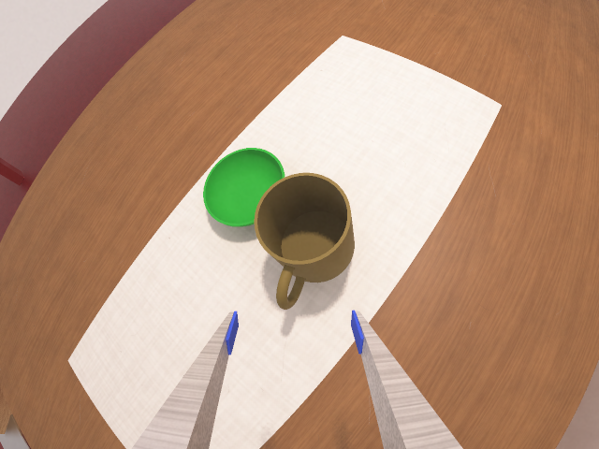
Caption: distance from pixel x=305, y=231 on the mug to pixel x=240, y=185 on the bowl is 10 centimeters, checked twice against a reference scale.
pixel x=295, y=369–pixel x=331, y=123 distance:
28.3 centimeters
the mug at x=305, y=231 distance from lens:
32.4 centimeters
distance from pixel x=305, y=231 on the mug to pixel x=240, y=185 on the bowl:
10 centimeters
